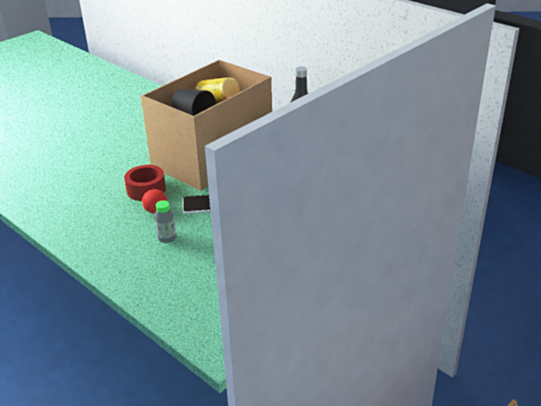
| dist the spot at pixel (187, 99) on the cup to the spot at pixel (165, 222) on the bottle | 0.4 metres. |
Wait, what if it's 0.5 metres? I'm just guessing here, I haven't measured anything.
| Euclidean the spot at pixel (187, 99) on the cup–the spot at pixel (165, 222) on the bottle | 0.4 metres. |
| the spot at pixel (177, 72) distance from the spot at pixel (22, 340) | 1.2 metres. |
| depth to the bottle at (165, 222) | 1.6 metres. |
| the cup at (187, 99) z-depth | 1.8 metres. |
